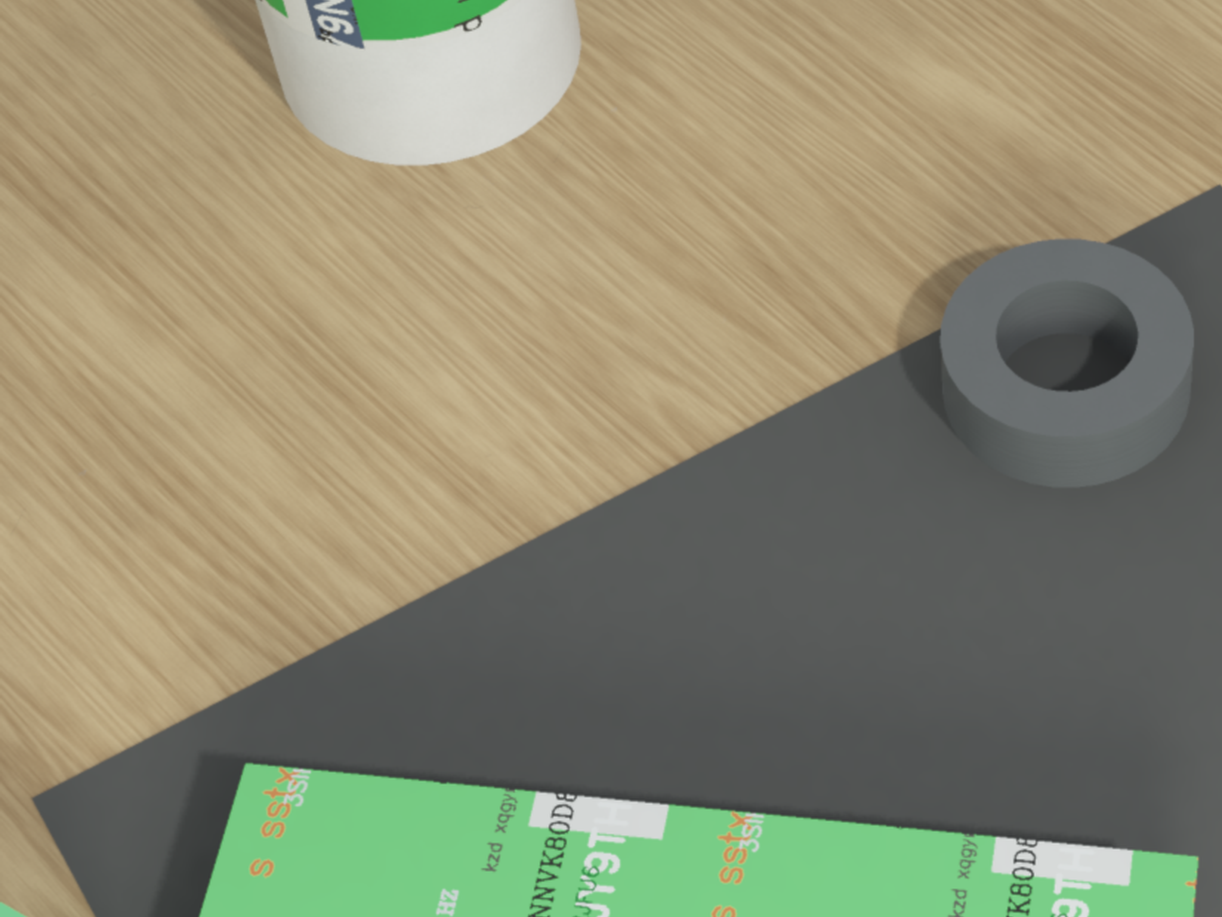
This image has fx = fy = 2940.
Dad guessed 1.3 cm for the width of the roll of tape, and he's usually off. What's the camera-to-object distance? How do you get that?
True size ≈ 5.6 cm
Opposite edges: (941, 363), (1191, 363)
Size in the image = 1191 − 941 = 250 px
Depth = focal length × true size ÷ size in the image = 2940 × 5.6 ÷ 250 = 65.9 cm
